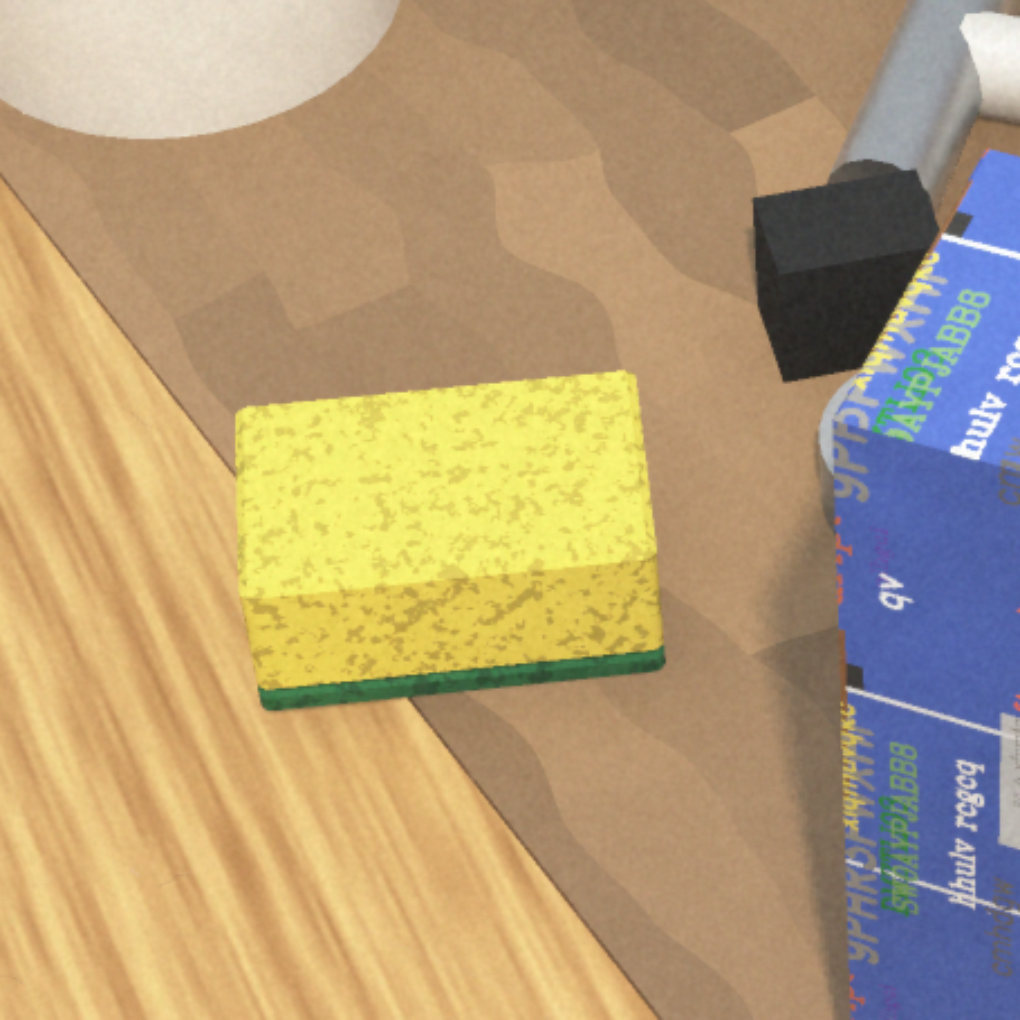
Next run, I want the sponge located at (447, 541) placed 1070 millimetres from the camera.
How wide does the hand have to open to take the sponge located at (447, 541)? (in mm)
approx. 85 mm
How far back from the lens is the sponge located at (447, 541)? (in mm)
approx. 817 mm
